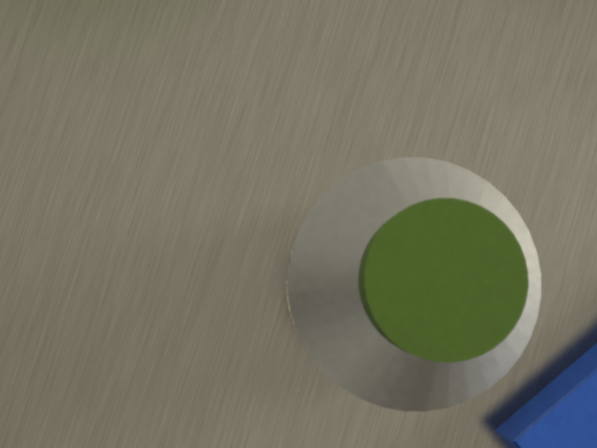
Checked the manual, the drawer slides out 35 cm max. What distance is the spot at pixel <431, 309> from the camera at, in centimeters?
16 cm
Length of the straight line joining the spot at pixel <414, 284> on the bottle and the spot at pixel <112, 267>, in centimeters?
15 cm
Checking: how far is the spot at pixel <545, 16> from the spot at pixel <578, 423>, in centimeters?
13 cm
